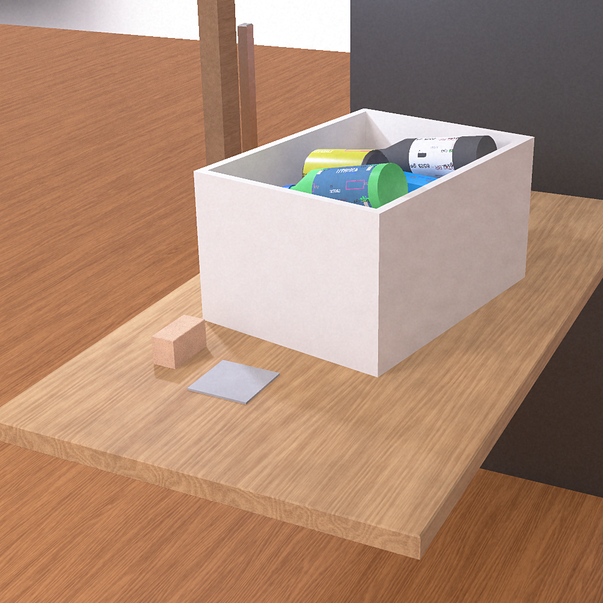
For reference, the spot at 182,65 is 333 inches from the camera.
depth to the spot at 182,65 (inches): 333
